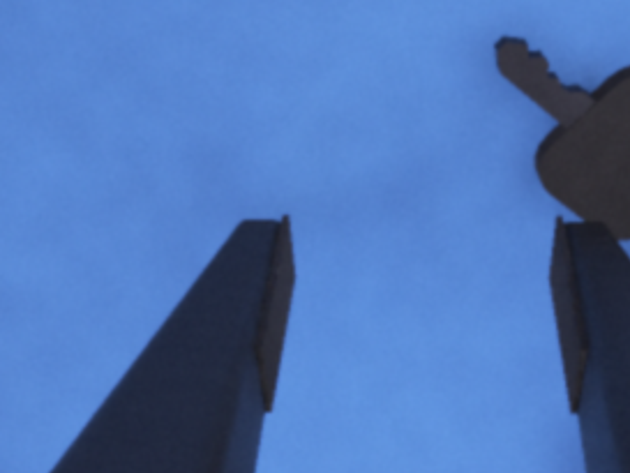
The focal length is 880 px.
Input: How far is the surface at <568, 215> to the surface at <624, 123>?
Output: 2.1cm
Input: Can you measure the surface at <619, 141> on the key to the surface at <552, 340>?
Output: 4.7cm
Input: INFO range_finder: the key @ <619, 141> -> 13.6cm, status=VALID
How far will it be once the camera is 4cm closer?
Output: 9.6cm
